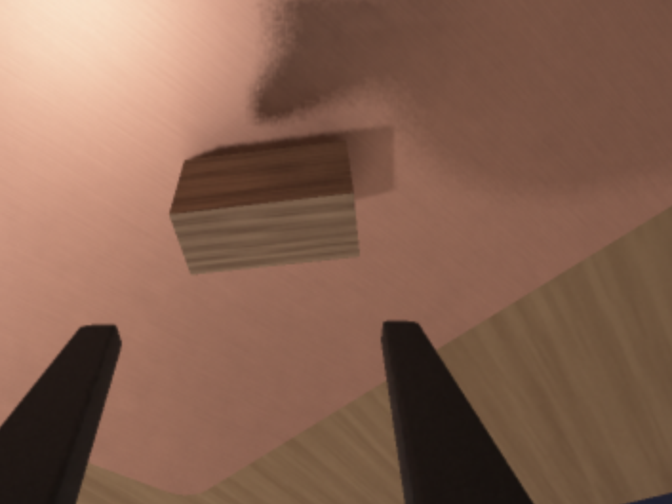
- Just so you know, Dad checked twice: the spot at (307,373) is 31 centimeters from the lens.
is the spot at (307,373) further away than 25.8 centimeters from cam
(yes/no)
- Yes.
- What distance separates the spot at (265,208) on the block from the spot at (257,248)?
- Approximately 1.9 centimeters.
